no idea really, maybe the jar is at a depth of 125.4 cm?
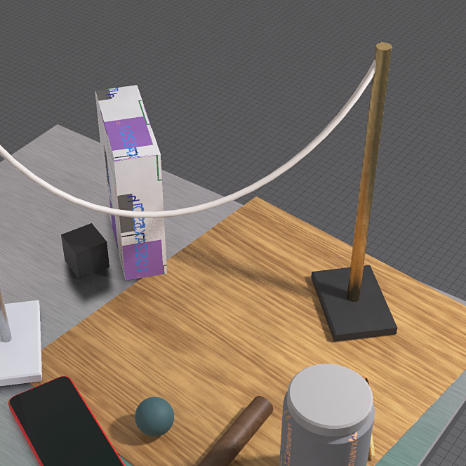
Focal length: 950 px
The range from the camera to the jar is 86.5 cm.
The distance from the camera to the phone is 102.6 cm.
